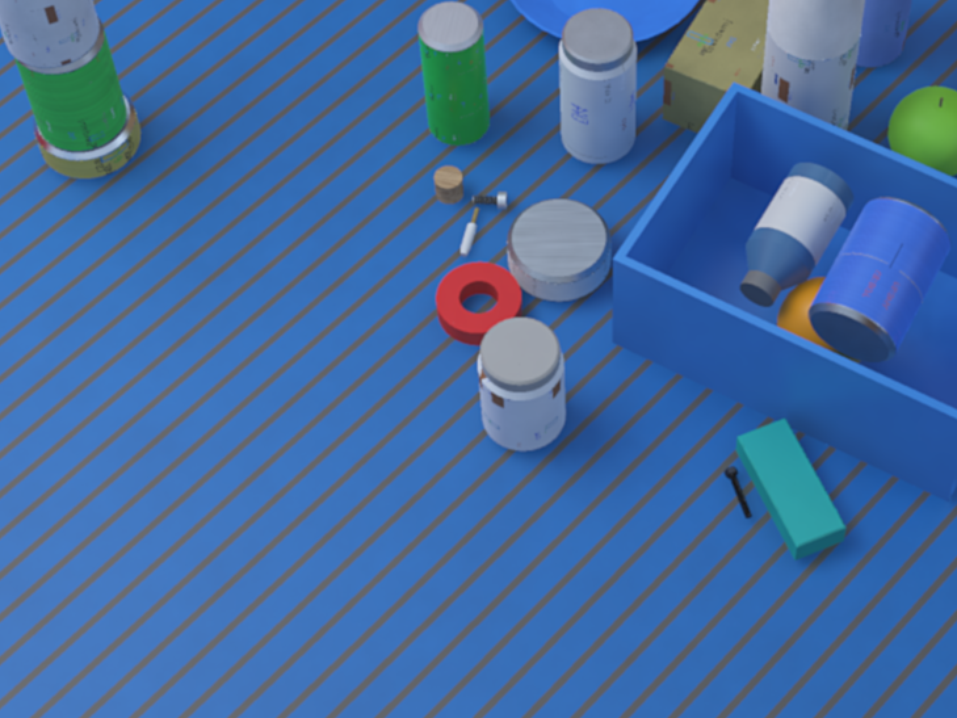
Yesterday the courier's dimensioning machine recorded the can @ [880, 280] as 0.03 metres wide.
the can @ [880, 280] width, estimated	0.03 metres
